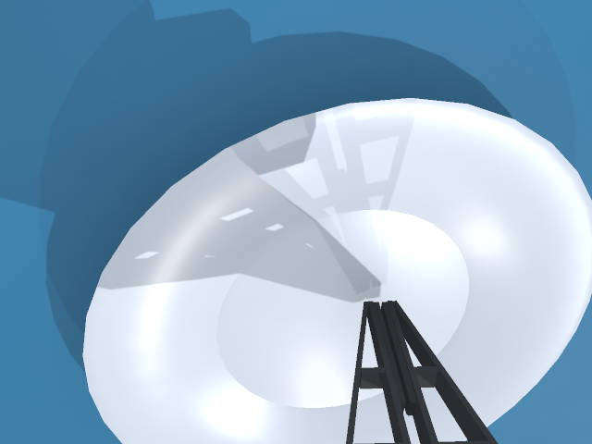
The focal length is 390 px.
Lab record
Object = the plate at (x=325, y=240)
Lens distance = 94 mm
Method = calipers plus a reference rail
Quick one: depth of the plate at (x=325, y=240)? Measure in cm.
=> 9.4 centimeters
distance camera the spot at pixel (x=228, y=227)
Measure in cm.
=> 8 centimeters
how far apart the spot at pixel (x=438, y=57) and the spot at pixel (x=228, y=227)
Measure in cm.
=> 5.6 centimeters
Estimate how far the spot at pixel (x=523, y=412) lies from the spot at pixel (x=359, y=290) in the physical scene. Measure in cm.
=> 11.1 centimeters
